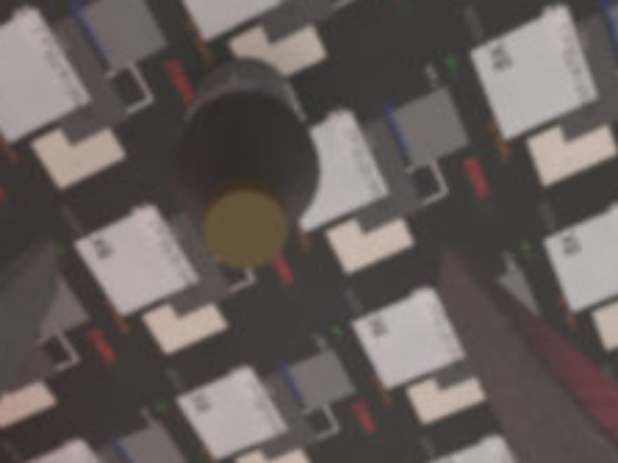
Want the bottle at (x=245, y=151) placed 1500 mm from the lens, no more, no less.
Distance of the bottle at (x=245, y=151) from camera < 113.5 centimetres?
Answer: yep
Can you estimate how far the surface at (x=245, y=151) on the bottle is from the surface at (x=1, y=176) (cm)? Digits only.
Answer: 25.4
